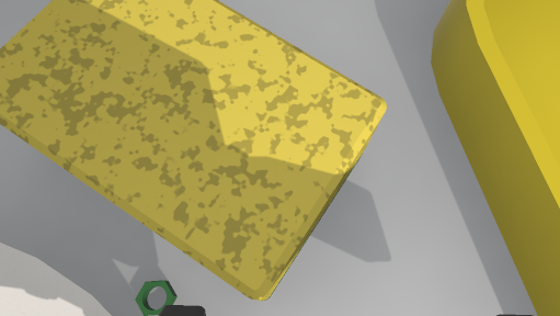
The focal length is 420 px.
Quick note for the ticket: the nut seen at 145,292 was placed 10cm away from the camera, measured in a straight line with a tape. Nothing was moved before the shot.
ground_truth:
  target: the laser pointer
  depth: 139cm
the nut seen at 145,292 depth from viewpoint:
10cm
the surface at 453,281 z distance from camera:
10cm
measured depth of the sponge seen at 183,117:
8cm
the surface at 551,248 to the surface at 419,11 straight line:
8cm
